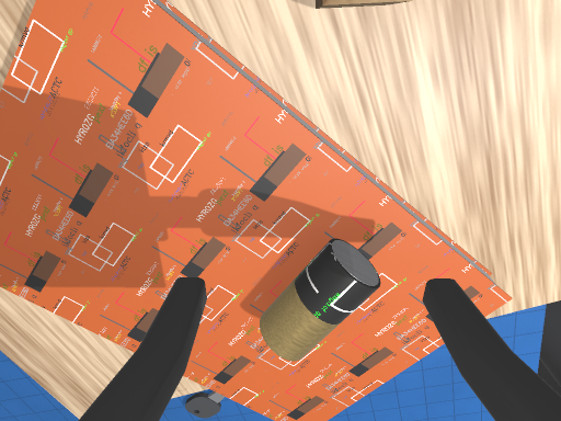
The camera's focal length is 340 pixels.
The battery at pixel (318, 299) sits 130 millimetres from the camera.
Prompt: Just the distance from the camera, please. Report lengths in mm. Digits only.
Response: 130

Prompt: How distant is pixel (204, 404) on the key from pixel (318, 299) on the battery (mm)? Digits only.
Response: 150

